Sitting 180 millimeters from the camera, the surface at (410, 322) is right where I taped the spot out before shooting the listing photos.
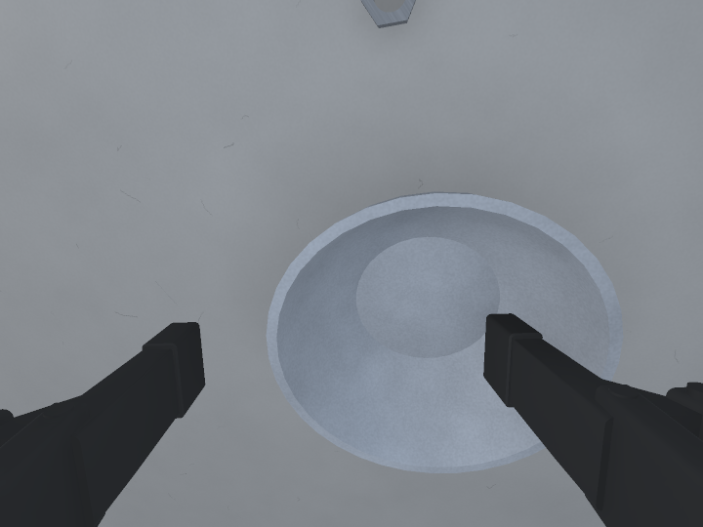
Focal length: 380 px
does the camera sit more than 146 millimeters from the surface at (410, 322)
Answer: Yes
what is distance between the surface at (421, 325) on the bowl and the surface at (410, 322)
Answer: 5 millimeters
